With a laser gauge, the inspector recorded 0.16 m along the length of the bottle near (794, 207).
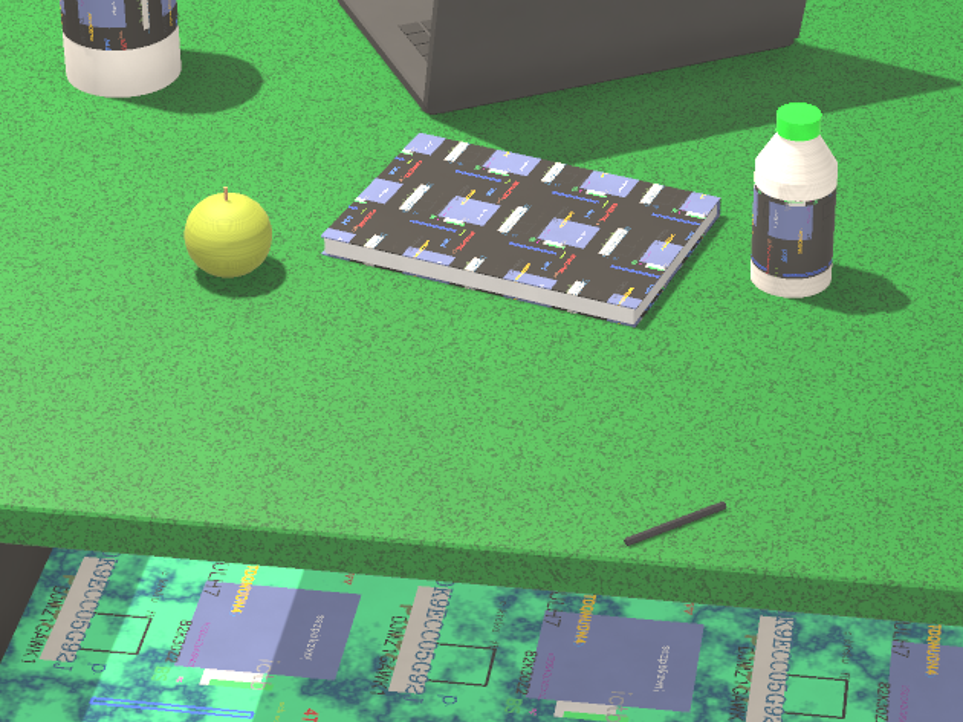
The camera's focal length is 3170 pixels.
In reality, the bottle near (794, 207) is 0.06 m wide.
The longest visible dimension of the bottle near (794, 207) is 0.16 m.
